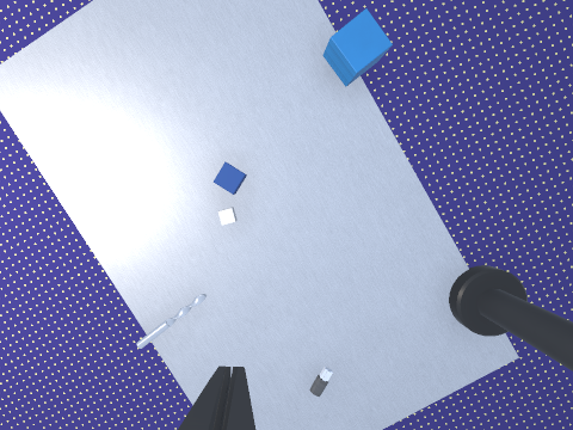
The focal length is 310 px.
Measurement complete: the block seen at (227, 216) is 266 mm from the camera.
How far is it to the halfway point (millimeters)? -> 133 mm
